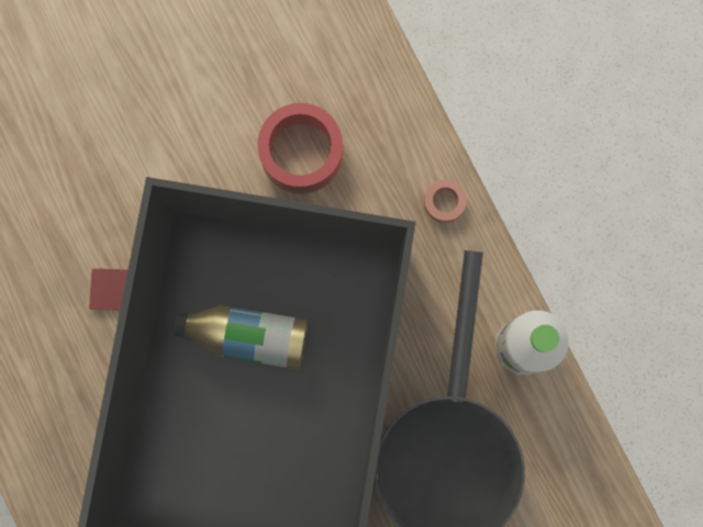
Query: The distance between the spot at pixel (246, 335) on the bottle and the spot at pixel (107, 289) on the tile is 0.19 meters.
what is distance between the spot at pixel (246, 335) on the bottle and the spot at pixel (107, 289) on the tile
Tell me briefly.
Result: Based on your figure, 0.19 meters.
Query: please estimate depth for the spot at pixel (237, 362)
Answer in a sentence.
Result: The depth is 1.38 meters.
